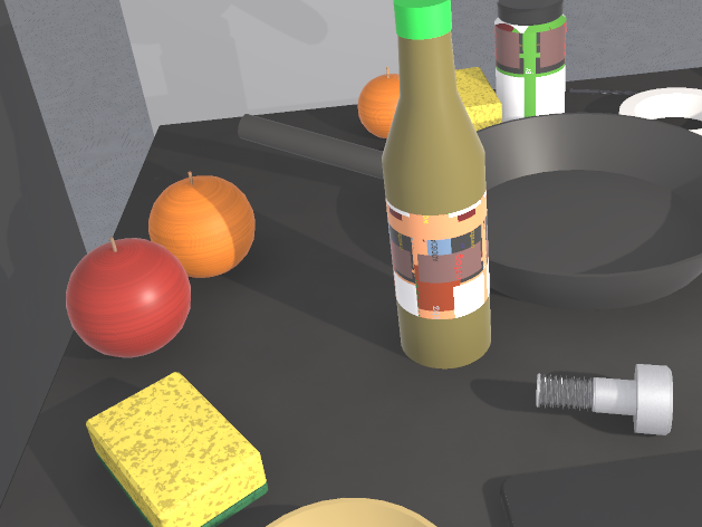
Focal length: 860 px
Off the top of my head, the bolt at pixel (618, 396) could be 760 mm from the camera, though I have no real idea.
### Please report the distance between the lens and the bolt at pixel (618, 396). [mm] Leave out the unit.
482

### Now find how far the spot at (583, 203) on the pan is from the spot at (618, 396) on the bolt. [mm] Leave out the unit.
243

